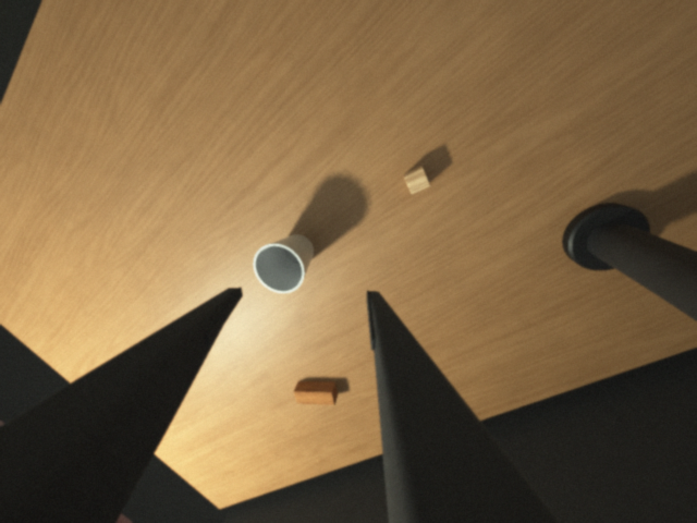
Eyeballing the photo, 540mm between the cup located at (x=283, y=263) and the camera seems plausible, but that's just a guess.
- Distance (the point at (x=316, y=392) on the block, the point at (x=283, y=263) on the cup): 277mm
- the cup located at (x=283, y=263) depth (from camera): 473mm
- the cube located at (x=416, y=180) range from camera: 379mm
